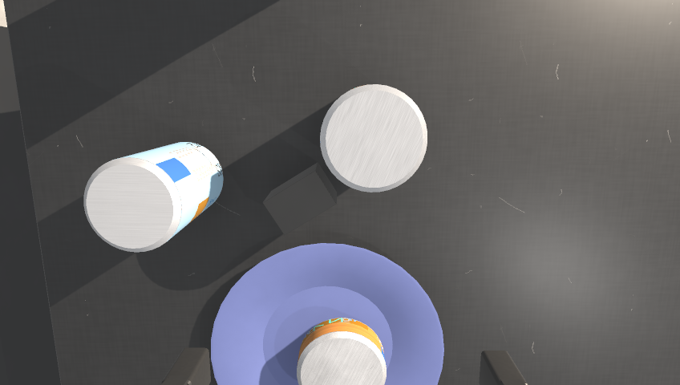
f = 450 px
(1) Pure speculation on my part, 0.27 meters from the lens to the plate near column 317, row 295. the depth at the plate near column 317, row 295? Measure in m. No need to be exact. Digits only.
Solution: 0.44
